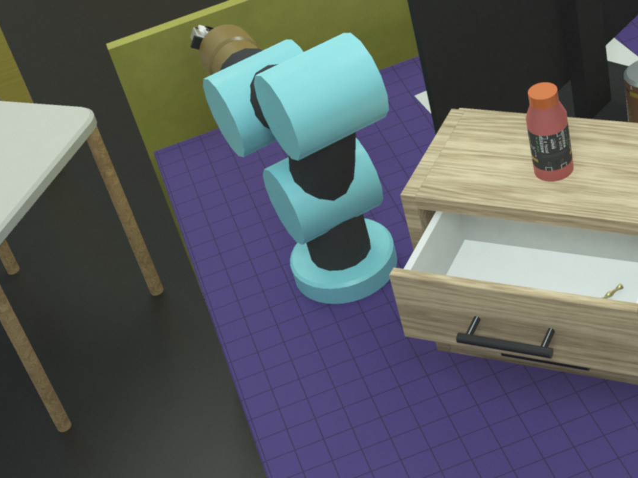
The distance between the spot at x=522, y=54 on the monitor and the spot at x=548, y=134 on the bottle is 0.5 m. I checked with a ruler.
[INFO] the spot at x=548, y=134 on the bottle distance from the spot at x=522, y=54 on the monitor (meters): 0.5
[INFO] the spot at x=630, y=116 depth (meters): 2.3
